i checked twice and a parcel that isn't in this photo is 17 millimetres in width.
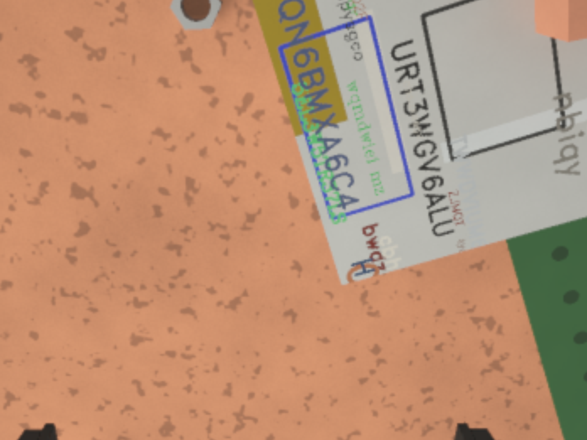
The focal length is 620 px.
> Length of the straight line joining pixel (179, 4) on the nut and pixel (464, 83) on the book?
About 83 millimetres
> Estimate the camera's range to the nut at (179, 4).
About 178 millimetres
